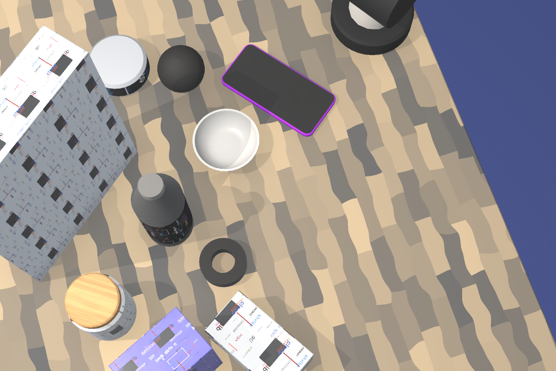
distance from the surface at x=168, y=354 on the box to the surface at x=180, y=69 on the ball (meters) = 0.407
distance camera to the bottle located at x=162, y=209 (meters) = 0.977
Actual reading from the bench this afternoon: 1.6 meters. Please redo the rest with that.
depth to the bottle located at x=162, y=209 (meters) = 1.6
